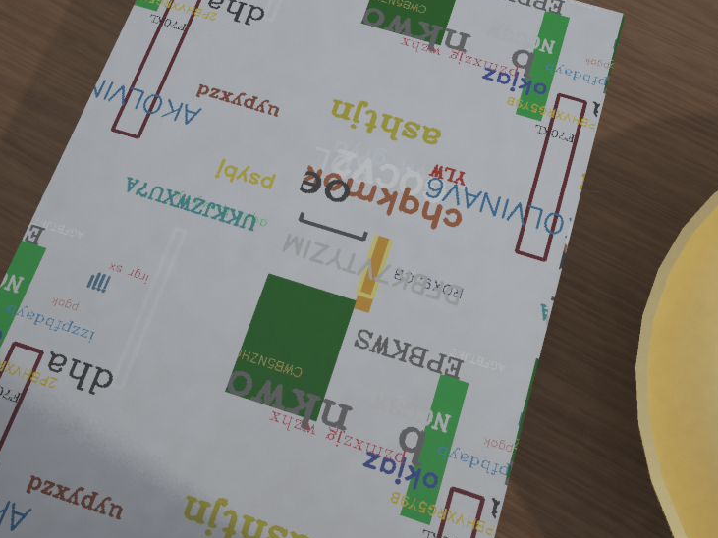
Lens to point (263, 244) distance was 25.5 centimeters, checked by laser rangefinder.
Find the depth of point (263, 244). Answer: 25.5 centimeters.
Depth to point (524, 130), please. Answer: 27.4 centimeters from the camera.
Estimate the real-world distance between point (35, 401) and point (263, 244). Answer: Straight line: 7.7 centimeters.
